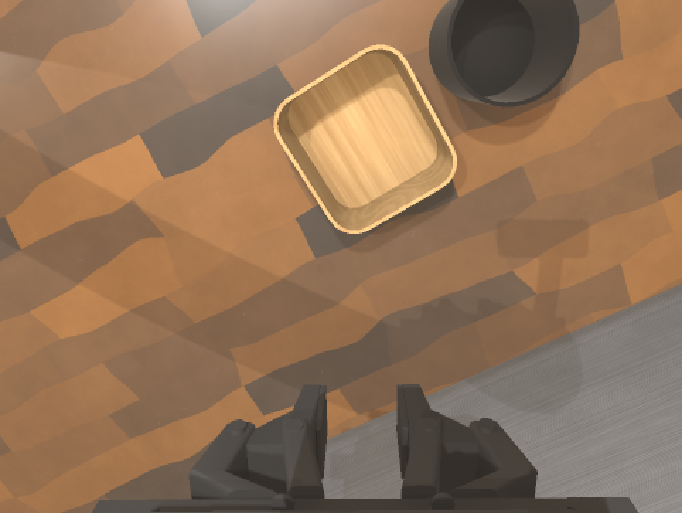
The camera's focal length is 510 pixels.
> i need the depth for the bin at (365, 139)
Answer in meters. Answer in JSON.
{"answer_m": 0.412}
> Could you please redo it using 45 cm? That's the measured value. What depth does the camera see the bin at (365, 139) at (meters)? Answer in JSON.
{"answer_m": 0.45}
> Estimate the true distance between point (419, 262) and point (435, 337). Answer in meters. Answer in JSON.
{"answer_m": 0.083}
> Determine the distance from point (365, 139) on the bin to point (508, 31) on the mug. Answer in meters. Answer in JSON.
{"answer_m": 0.149}
